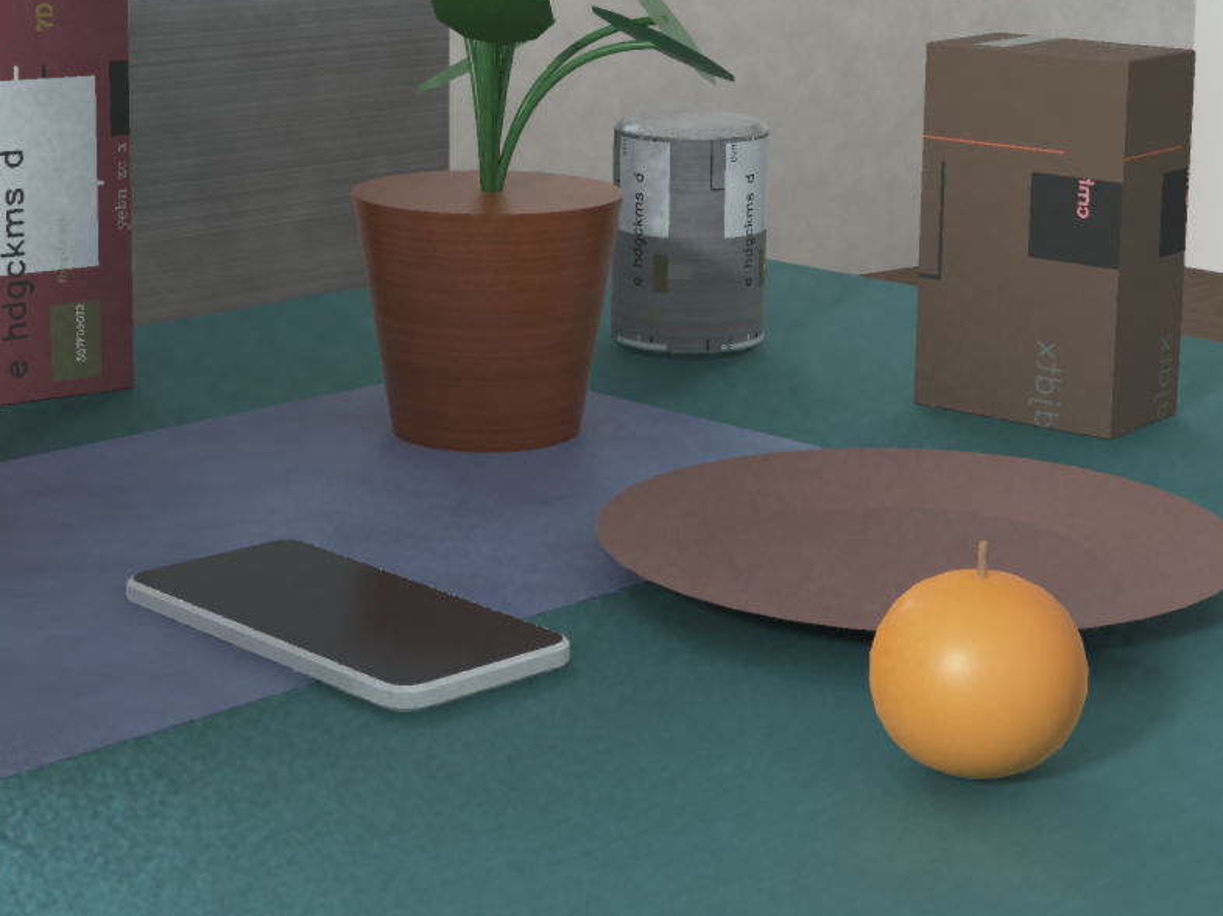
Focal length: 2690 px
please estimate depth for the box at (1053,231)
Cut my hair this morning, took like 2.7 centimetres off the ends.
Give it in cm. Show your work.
Real span ≈ 11.4 cm
Opposite edges: (919, 228), (1184, 242)
Apparent span = √((1184 - 919)² + (242 - 228)²) = 265 px
Depth = focal length × real span / apparent span = 2690 × 11.4 / 265 = 115.7 cm
